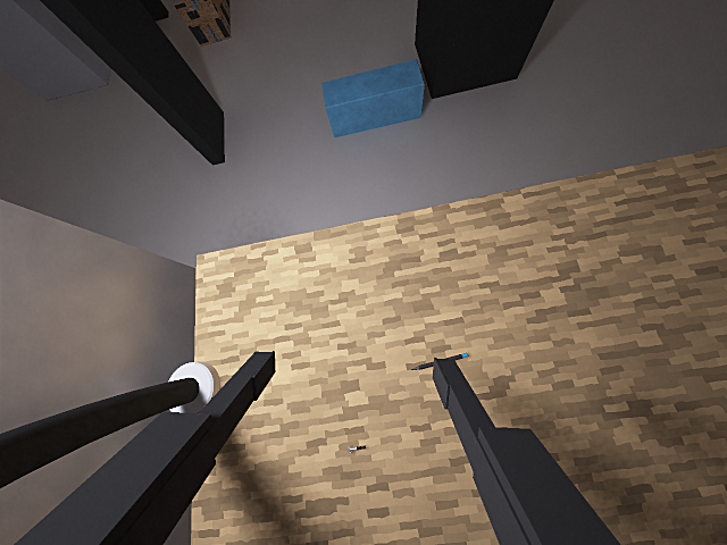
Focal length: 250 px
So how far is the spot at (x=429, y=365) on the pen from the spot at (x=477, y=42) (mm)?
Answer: 1583
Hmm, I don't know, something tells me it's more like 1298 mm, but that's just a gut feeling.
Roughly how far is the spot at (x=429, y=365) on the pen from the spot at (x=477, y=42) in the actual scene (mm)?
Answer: 1583
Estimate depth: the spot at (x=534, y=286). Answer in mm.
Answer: 427
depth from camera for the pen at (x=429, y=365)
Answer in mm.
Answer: 409
